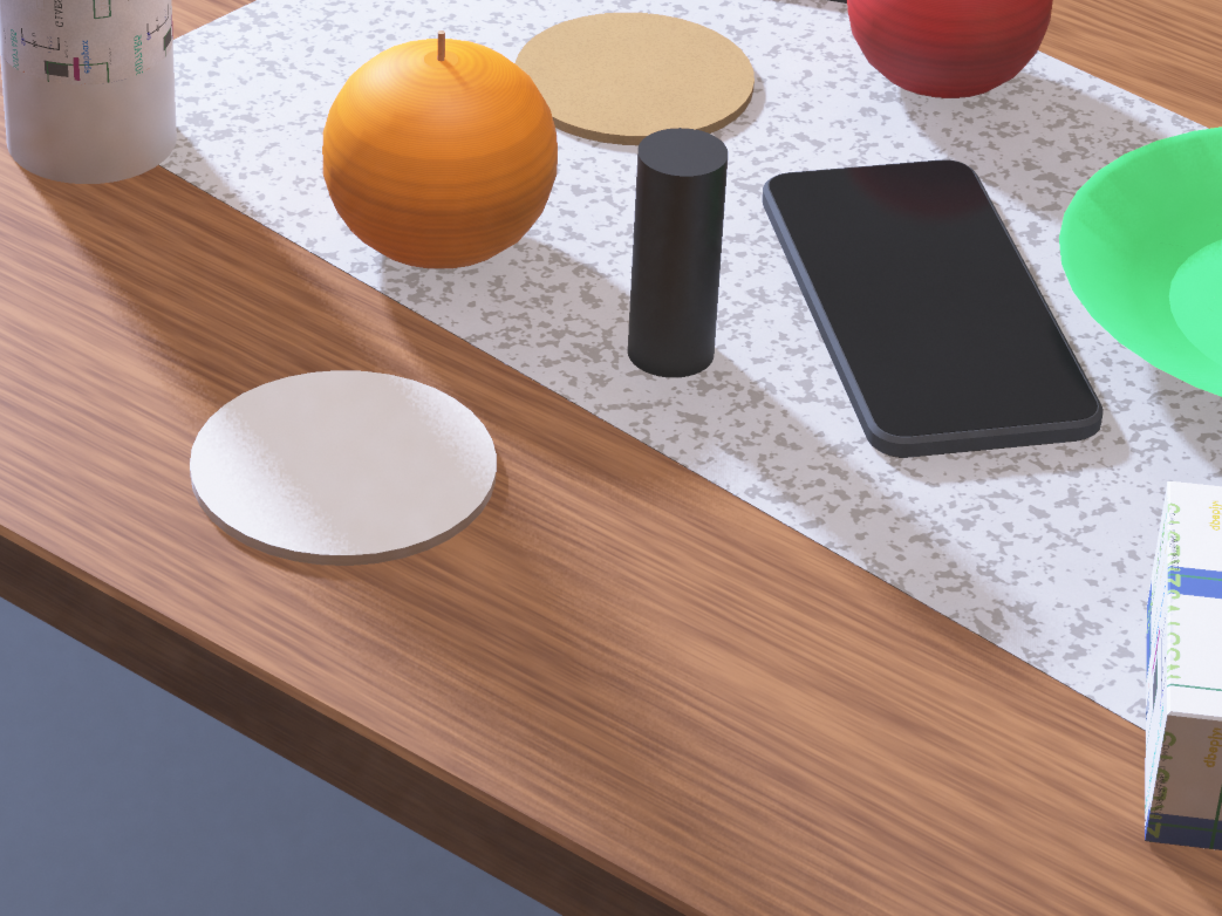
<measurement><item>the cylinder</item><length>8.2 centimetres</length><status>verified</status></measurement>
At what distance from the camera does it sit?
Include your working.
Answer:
Actual size = 8.2 cm (given)
Edges: (671, 376), (684, 128)
Apparent size = √((684 - 671)² + (376 - 128)²) = 248 px
Focal length ≈ 3560 px
Depth = focal length × actual size / apparent size = 3560 × 8.2 / 248 = 117.7 cm
